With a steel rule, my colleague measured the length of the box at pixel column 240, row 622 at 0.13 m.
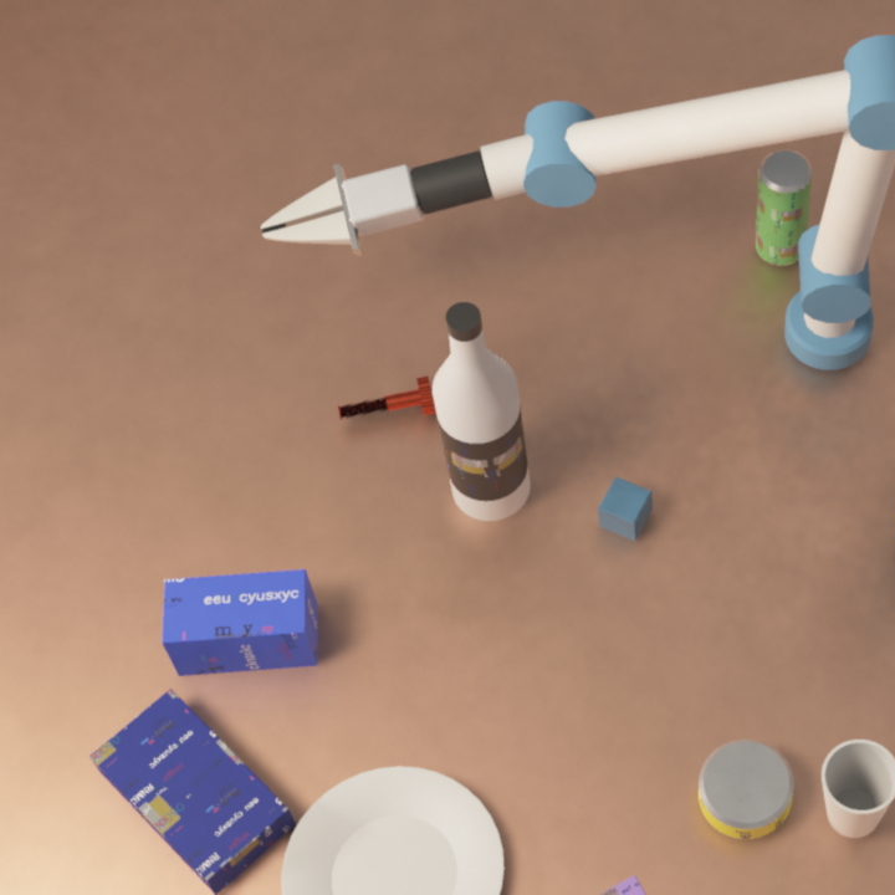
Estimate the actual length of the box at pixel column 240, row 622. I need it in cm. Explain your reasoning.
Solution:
Physical size = 13.0 cm (your figure)
There's nothing to calculate: the length is 13.0 cm.
